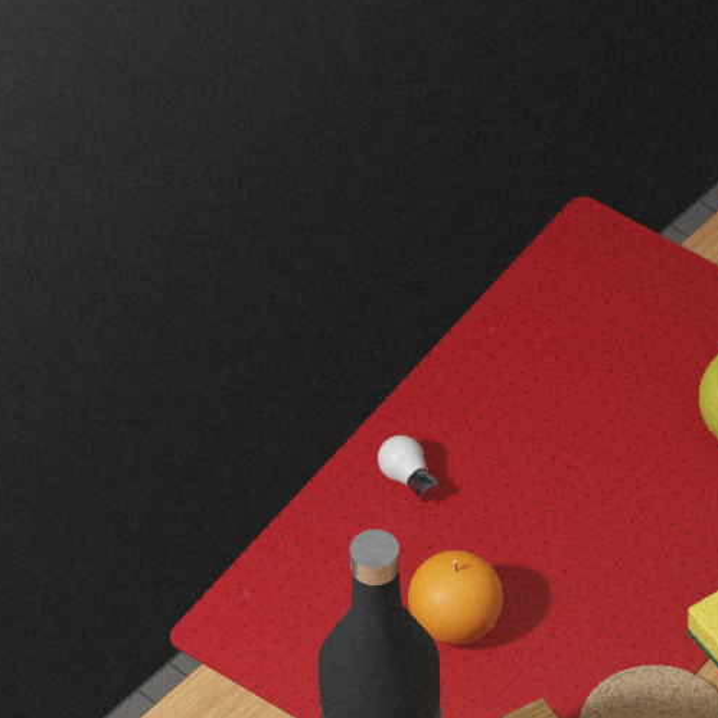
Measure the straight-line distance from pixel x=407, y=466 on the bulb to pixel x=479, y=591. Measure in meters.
The Euclidean distance from pixel x=407, y=466 on the bulb to pixel x=479, y=591 measures 0.14 m.
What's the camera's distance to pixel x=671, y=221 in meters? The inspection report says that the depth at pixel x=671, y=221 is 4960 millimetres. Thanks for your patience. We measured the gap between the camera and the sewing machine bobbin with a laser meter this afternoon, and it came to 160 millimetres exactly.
Pixel x=671, y=221 sits 4.96 m from the camera.
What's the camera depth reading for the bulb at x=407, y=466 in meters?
Relative to the camera, the bulb at x=407, y=466 sits at a depth of 4.01 m.
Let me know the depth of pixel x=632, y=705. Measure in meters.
The camera depth at pixel x=632, y=705 is 3.9 m.
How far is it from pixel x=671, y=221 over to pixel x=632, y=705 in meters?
Measured point to point, pixel x=671, y=221 and pixel x=632, y=705 are 1.12 m apart.
